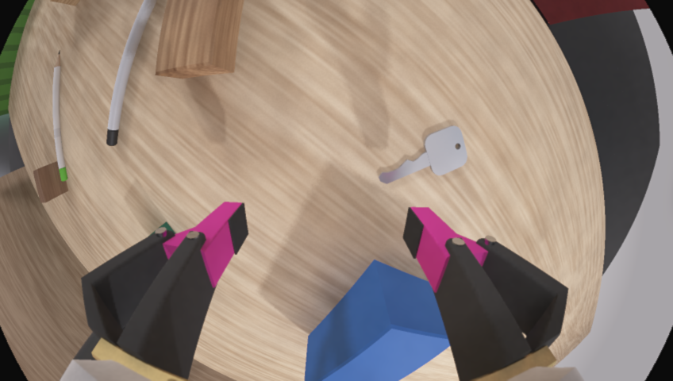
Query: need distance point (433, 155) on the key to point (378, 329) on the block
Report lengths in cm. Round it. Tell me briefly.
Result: ~10 cm
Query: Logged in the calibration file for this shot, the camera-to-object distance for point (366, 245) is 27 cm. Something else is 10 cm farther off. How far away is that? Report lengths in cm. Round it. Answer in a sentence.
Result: Going by the figure you gave, it's 37 cm.
